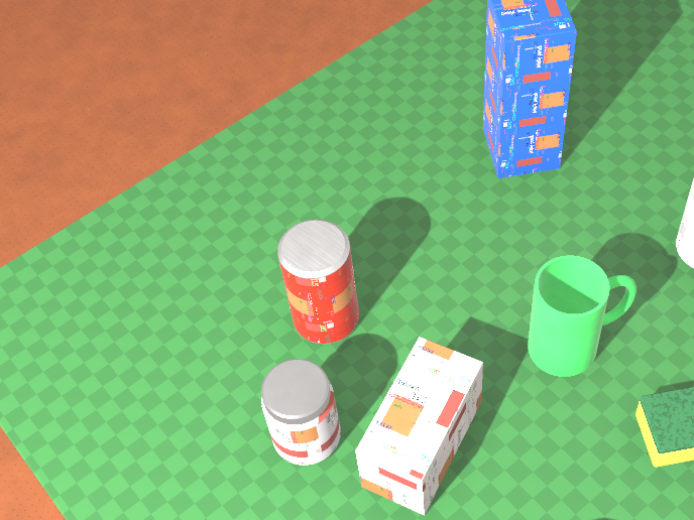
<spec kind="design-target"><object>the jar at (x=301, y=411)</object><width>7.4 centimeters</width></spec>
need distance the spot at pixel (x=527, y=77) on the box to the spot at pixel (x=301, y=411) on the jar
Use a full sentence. The distance from the spot at pixel (x=527, y=77) on the box to the spot at pixel (x=301, y=411) on the jar is 39.6 centimeters.
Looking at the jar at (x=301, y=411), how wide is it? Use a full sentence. For the jar at (x=301, y=411), the width is 6.1 centimeters.
